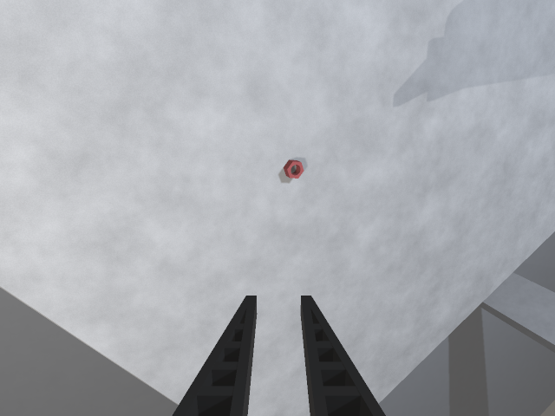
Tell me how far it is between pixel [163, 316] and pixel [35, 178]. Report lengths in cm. 19.5 centimeters.
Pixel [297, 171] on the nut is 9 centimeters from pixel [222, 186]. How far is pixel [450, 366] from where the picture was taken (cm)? 245.6 centimeters.
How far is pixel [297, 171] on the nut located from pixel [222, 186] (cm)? 9 centimeters.
